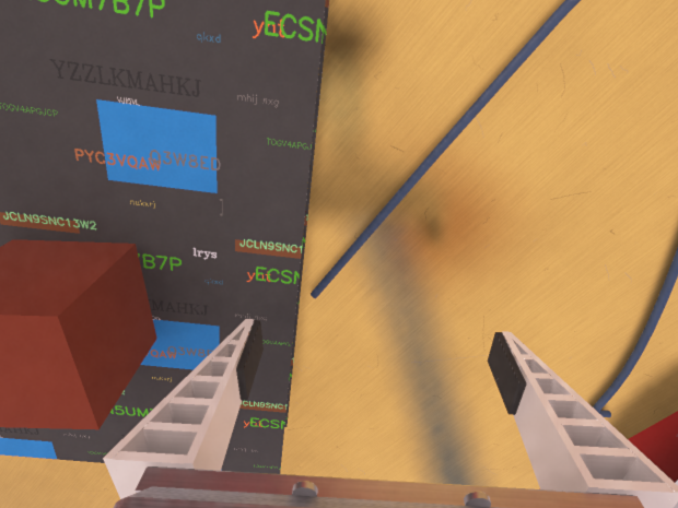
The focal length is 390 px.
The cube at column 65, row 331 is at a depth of 100 mm.
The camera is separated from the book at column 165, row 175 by 122 mm.
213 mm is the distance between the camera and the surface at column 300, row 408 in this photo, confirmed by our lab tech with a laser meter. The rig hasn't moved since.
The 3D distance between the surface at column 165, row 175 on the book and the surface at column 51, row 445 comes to 151 mm.
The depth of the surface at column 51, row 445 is 182 mm.
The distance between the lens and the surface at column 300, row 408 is 213 mm.
